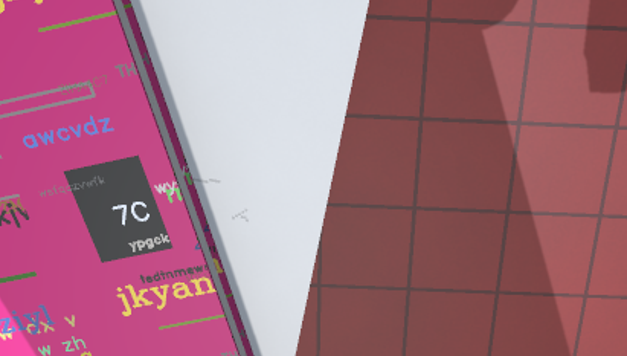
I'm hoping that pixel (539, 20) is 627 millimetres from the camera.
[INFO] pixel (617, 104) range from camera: 154 millimetres
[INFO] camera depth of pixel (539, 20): 148 millimetres
